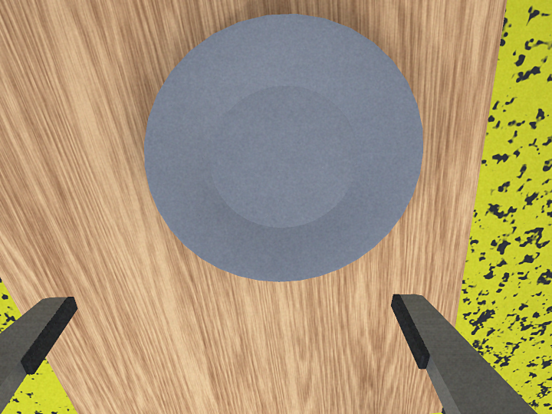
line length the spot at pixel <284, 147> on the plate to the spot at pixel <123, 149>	0.108 m
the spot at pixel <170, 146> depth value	0.224 m
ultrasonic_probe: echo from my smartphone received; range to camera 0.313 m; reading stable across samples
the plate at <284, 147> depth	0.239 m
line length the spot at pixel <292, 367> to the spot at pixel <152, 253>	0.175 m
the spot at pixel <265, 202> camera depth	0.256 m
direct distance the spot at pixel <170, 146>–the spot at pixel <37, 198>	0.11 m
